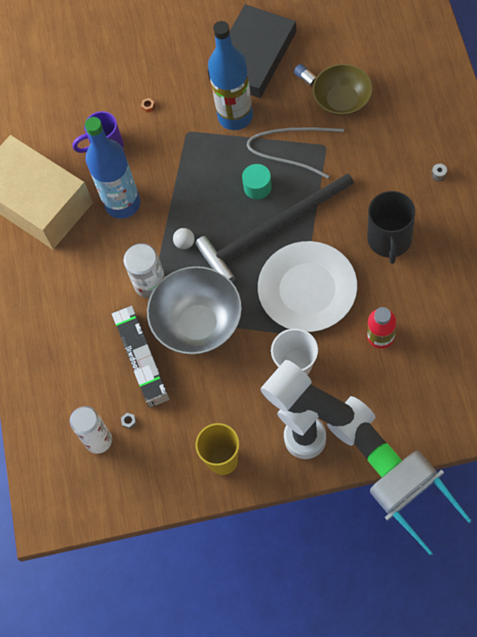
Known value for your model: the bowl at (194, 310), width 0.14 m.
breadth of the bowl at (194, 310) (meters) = 0.14
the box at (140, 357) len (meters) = 0.16
